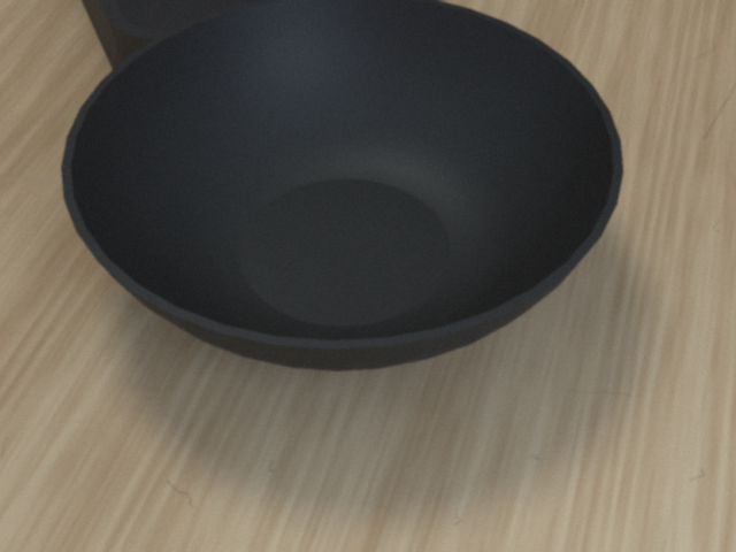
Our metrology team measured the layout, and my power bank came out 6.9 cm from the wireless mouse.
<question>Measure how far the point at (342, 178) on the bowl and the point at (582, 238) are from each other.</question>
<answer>11.1 cm</answer>
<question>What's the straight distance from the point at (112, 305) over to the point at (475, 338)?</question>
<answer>13.1 cm</answer>
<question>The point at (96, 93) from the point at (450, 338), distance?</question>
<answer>15.3 cm</answer>
